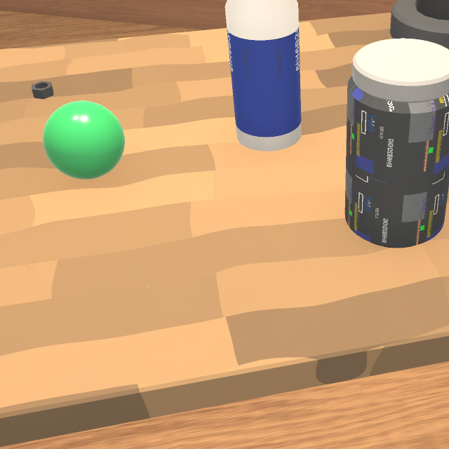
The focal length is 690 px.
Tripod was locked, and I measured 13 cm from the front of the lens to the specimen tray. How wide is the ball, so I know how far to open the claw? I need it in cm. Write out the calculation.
Depth: about 57.1 cm
Edges: (43, 140), (124, 140)
Size in the image = 124 - 43 = 81 px
Real size = depth * size in the image / focal length = 57.1 * 81 / 690 = 6.7 cm
